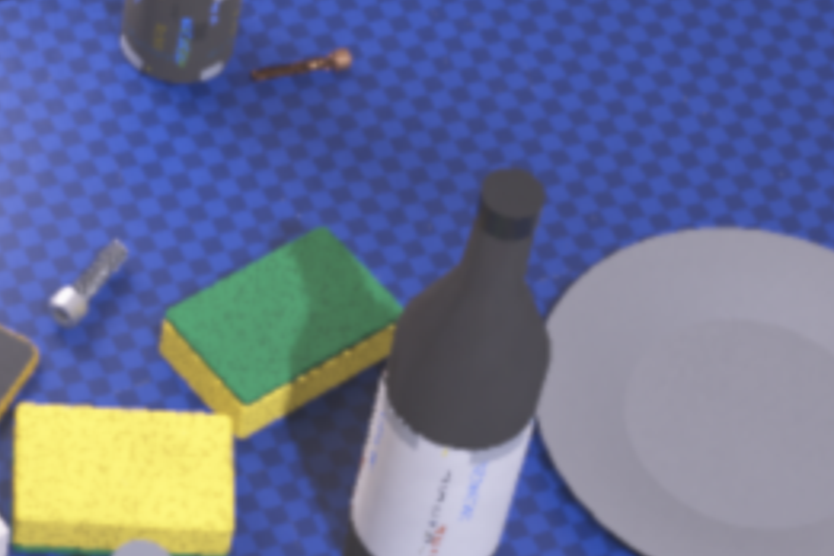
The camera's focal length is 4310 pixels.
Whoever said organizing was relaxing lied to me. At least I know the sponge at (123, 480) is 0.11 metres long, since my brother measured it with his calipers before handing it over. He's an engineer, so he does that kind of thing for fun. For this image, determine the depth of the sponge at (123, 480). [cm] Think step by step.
Physical span = 11.0 cm (given)
Opposite edges: (15, 477), (232, 489)
Apparent span = √((232 − 15)² + (489 − 477)²) = 217 px
Depth = focal length × physical span / apparent span = 4310 × 11.0 / 217 = 218.5 cm
